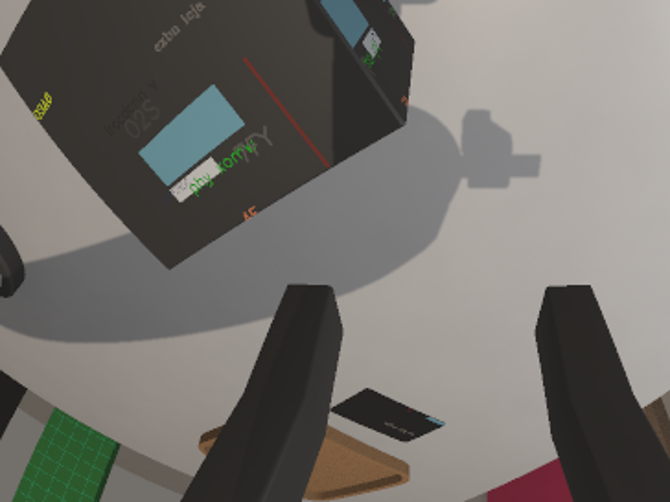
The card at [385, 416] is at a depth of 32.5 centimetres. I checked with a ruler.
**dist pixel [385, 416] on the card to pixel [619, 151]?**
25.2 centimetres

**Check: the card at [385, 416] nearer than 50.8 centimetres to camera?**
Yes

